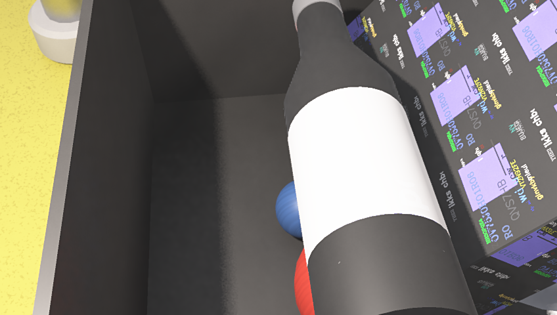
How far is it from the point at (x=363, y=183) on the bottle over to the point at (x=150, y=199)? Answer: 22.3 cm
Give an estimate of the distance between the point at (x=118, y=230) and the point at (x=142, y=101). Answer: 13.6 cm
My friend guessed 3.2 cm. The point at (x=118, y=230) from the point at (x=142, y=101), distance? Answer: 13.6 cm
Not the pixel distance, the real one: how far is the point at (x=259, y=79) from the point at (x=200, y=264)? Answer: 15.8 cm
